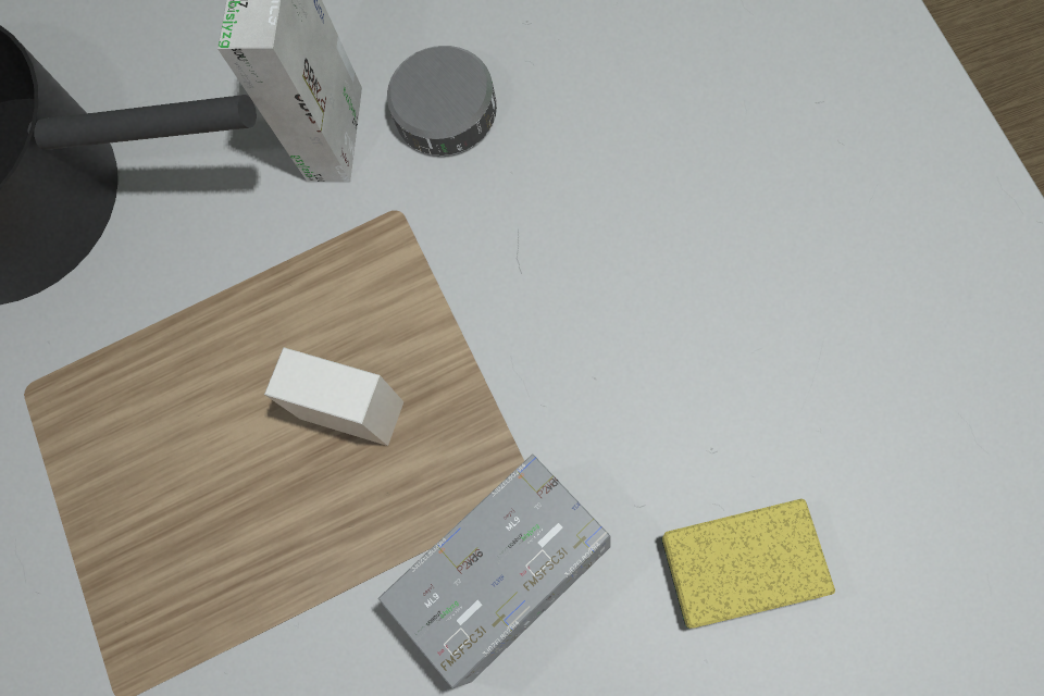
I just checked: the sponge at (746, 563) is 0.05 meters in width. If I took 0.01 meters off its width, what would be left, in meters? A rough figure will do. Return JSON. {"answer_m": 0.04}
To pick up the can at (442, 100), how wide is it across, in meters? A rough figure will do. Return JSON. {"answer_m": 0.07}
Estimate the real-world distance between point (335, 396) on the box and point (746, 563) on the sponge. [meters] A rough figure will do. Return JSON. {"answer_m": 0.23}
